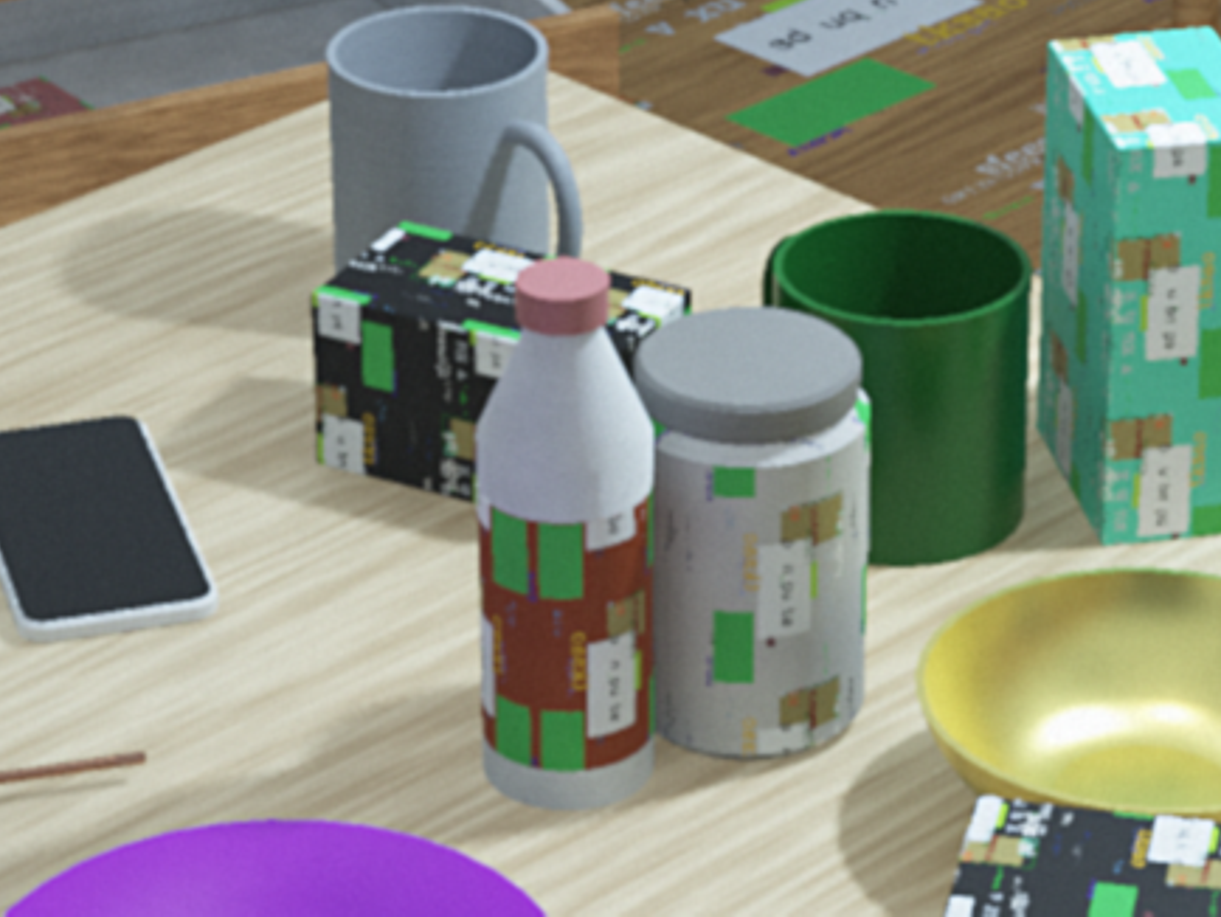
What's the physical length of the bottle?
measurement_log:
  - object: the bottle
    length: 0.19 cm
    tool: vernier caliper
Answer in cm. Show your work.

0.19 cm can't be right, so I'll go by the picture.
Depth: about 167.3 cm
Endpoints: (564, 260), (564, 808)
Span in pixels = 808 - 260 = 548 px
Focal length: about 5170 px
Real span = depth * span in pixels / focal length = 167.3 * 548 / 5170 = 17.7 cm
